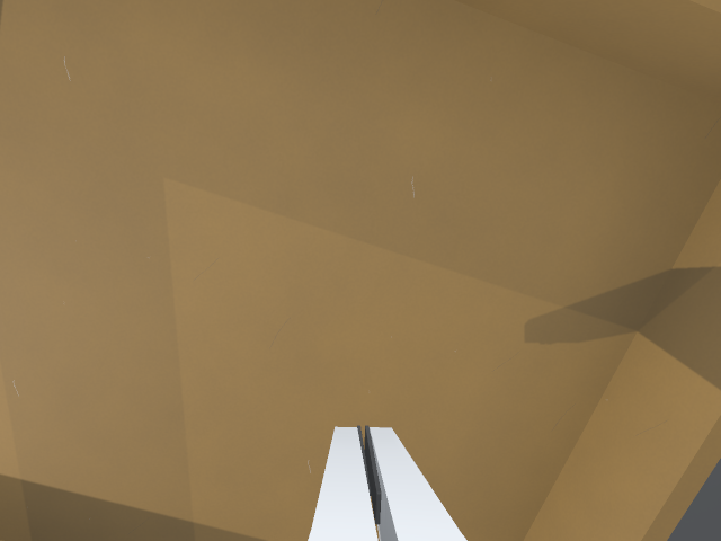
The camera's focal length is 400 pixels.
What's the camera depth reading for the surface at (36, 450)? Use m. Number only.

0.122

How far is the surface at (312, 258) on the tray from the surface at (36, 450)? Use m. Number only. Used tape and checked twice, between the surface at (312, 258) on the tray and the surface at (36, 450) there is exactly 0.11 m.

0.11

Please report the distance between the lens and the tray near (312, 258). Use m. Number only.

0.115

